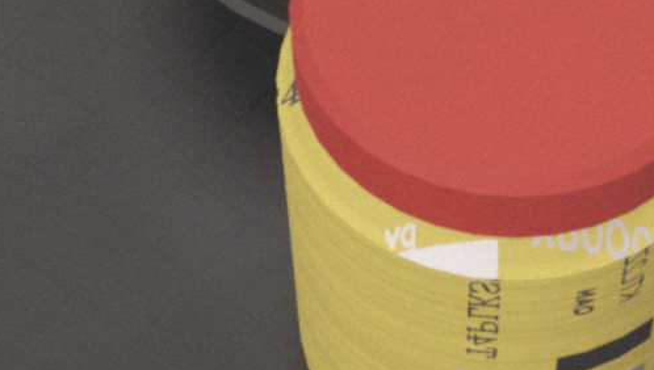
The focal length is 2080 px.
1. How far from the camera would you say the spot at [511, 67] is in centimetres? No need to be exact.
30cm.
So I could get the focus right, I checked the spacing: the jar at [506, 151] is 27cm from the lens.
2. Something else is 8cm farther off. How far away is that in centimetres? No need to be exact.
35cm.
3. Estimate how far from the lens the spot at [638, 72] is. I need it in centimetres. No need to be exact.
28cm.
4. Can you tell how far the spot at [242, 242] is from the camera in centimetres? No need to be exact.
37cm.
